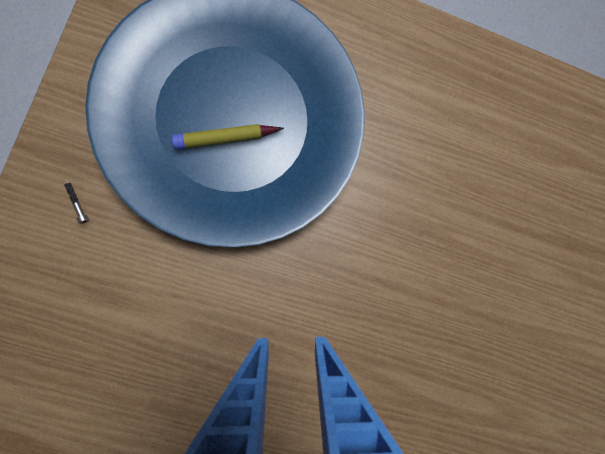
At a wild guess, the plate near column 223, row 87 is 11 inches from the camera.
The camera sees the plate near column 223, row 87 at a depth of 14 inches.
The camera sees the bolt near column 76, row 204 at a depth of 13 inches.
